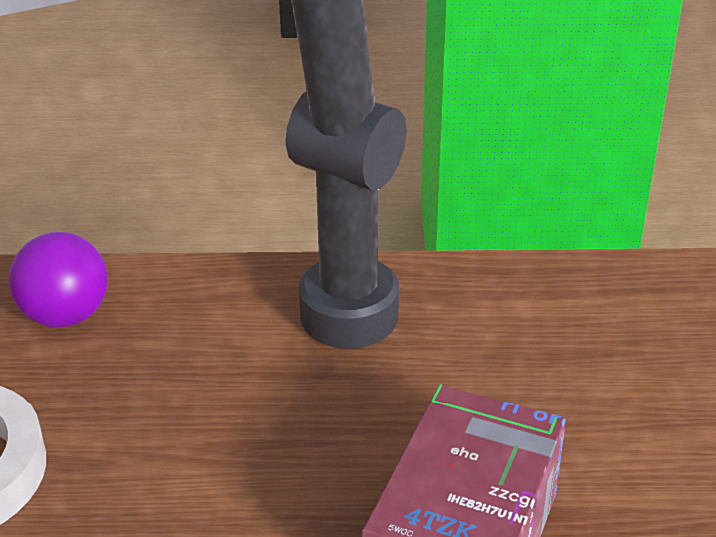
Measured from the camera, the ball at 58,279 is 804mm away.
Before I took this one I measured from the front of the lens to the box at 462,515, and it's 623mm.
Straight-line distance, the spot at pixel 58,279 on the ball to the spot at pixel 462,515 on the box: 338mm.
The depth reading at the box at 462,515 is 623mm.
